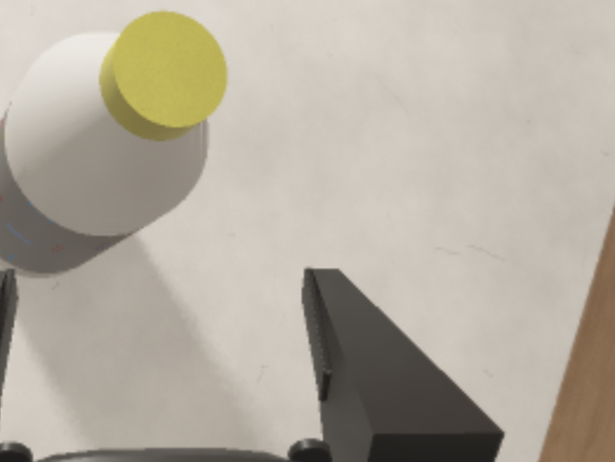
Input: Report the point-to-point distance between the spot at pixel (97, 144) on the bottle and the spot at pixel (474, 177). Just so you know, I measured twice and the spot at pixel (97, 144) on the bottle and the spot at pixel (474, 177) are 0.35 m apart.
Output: 0.35 m
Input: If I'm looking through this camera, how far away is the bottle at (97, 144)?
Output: 0.307 m
